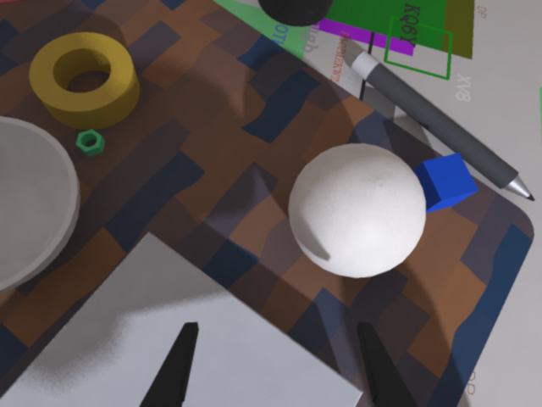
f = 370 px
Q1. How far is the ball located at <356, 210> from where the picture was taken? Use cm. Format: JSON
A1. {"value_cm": 15.5}

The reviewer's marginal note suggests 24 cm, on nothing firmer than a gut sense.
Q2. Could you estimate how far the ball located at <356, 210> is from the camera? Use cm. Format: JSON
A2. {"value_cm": 15.5}

